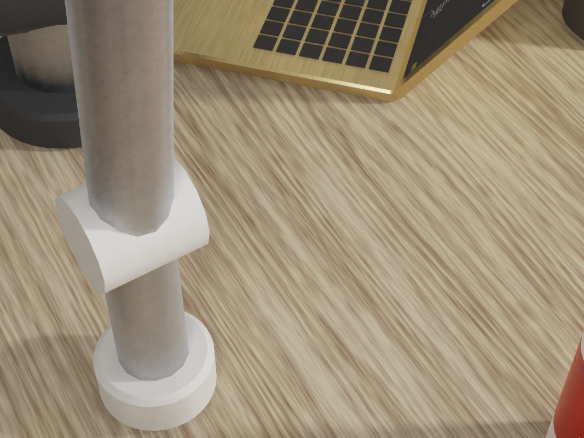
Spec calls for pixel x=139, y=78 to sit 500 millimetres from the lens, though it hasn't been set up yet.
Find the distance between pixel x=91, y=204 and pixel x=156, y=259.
44 millimetres
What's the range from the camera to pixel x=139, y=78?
435 millimetres
